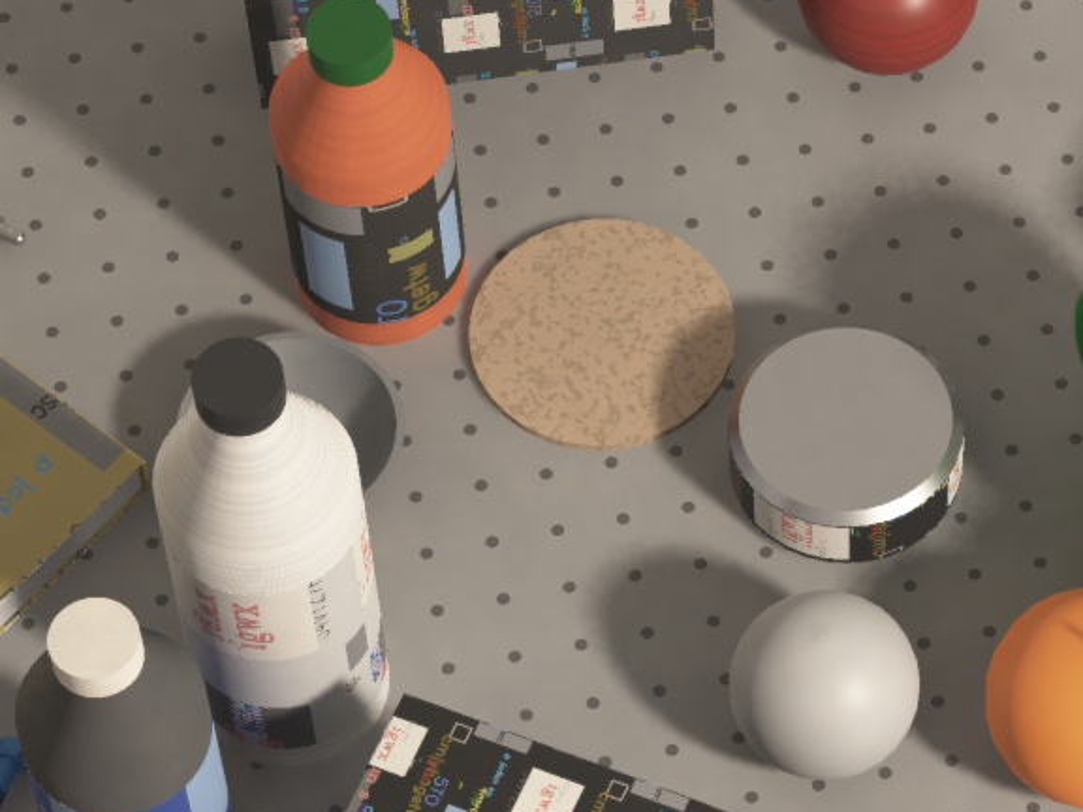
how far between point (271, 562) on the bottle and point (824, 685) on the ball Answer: 20 cm
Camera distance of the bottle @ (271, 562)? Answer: 181 cm
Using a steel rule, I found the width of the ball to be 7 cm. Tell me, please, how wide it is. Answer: 7 cm
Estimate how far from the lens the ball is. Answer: 203 cm
